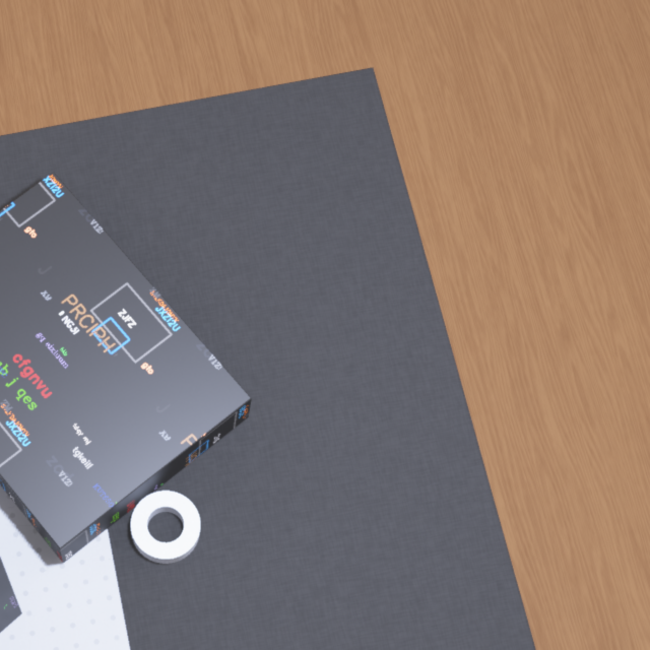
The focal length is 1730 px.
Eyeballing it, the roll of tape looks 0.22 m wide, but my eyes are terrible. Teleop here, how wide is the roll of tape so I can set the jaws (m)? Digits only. 0.06
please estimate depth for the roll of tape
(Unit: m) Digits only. 1.47
